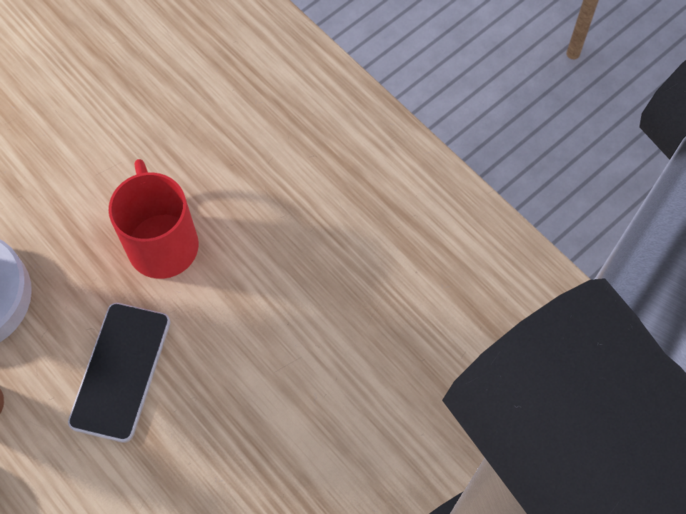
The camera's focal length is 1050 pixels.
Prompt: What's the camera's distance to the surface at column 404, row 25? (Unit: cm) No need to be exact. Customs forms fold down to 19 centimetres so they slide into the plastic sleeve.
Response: Approximately 219 centimetres

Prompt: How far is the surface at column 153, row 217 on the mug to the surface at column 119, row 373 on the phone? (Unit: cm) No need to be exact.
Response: Approximately 18 centimetres

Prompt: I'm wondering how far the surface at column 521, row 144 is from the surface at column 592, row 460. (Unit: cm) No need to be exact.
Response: Approximately 166 centimetres

